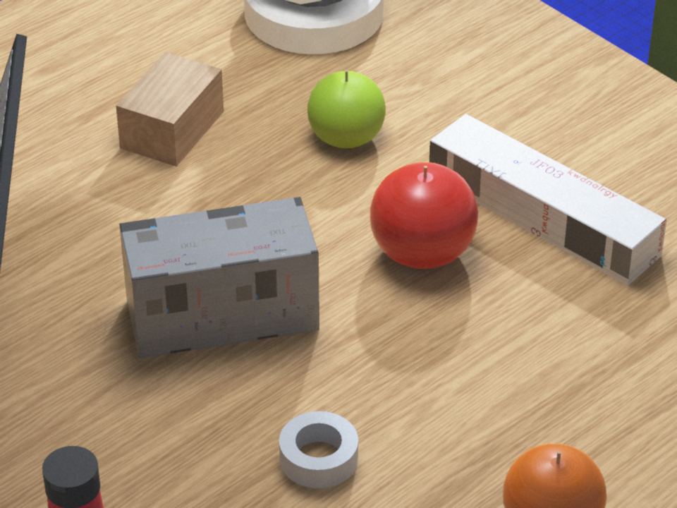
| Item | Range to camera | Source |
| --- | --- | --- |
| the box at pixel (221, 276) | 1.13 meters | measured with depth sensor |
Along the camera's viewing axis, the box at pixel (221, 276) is 1.13 meters out.
